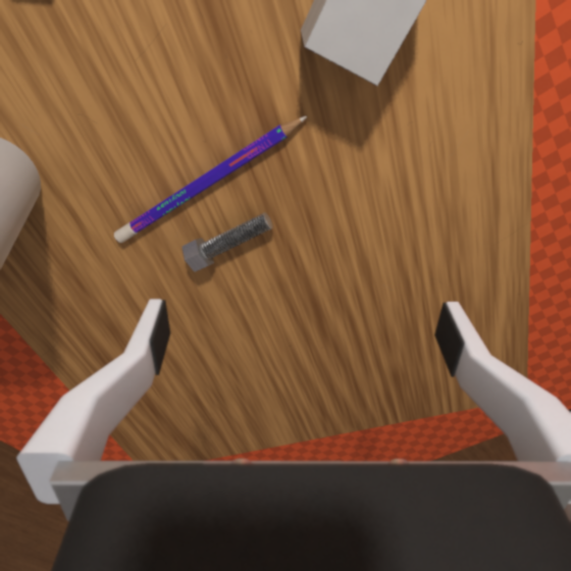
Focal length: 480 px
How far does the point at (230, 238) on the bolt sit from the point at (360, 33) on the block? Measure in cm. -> 14.2 cm.
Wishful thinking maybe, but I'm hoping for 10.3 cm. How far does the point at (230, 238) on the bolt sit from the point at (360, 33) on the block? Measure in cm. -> 14.2 cm.
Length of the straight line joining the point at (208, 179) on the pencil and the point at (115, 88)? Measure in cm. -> 6.9 cm.
